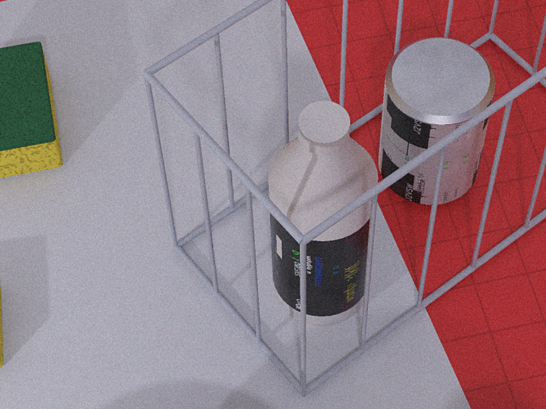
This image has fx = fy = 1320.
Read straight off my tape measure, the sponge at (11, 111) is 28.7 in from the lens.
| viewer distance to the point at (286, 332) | 27.1 in |
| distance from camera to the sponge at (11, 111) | 28.7 in |
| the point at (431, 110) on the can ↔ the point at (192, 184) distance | 6 in |
